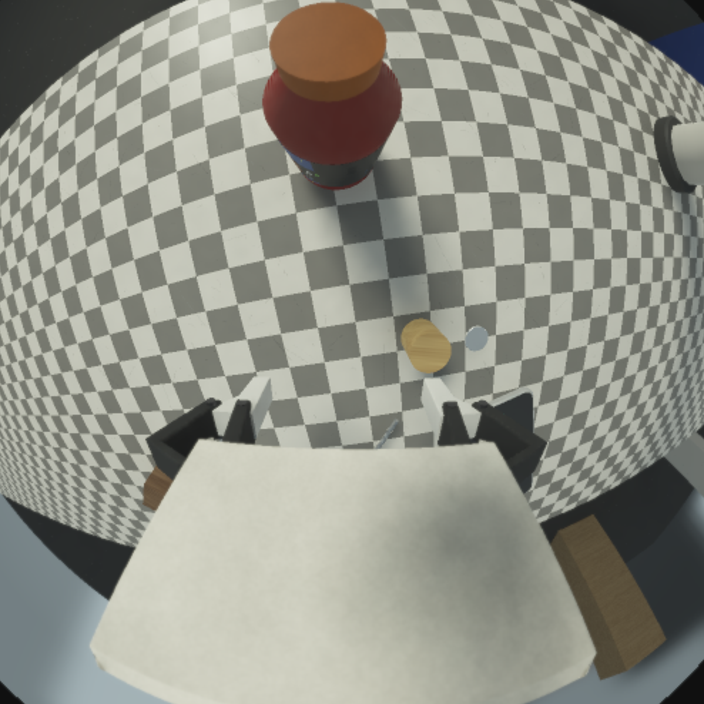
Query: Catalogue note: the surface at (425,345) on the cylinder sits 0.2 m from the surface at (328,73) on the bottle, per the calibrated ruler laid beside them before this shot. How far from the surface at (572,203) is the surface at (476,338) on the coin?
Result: 0.18 m
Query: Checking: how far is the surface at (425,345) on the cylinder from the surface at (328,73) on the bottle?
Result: 0.2 m
